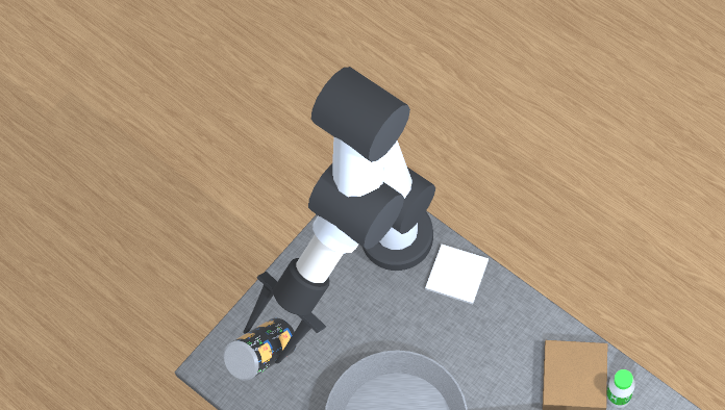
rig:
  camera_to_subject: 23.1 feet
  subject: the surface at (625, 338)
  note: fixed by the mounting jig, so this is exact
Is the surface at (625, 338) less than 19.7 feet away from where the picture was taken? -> no
